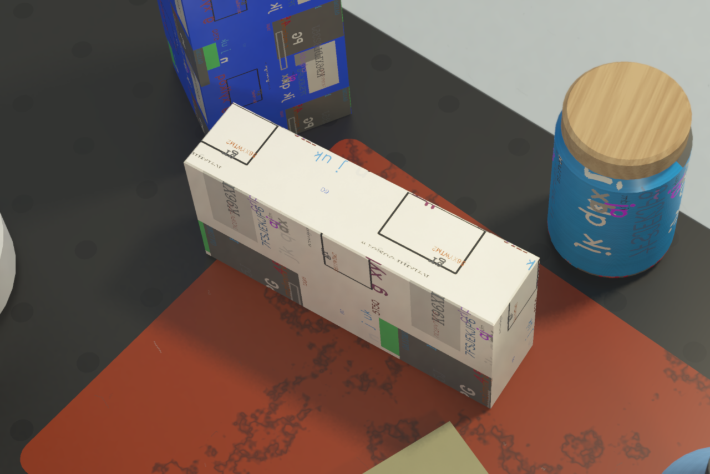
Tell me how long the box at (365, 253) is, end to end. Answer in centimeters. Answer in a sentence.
The overall length of the box at (365, 253) works out to 18.5 cm.
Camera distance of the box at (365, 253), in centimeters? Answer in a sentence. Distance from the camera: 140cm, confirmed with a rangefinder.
The box at (365, 253) has a depth from the camera of 140 cm.
